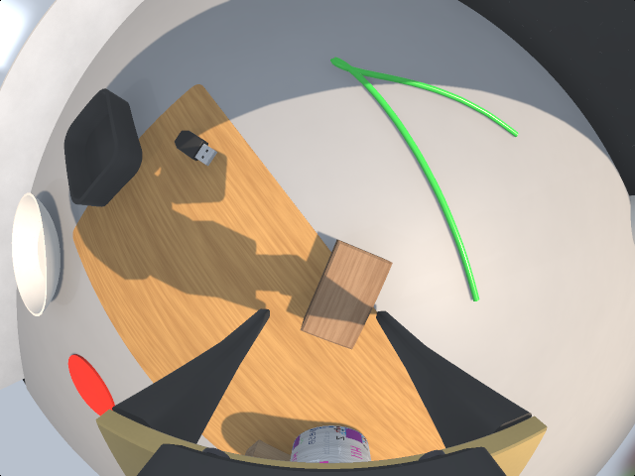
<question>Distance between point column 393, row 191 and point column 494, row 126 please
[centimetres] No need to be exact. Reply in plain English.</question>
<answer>roughly 11 cm</answer>
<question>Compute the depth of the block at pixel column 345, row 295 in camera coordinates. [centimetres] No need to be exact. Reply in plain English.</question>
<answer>13 cm or so.</answer>
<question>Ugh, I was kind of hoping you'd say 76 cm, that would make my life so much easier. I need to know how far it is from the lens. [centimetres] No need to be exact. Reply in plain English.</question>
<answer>That's 13 cm.</answer>
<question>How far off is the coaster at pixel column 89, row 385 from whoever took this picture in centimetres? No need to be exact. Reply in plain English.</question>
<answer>Somewhere near 17 cm.</answer>
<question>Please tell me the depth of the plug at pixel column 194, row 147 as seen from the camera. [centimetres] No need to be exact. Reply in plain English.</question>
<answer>15 cm, roughly.</answer>
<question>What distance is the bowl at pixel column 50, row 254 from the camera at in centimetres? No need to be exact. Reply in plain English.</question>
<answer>Roughly 14 cm.</answer>
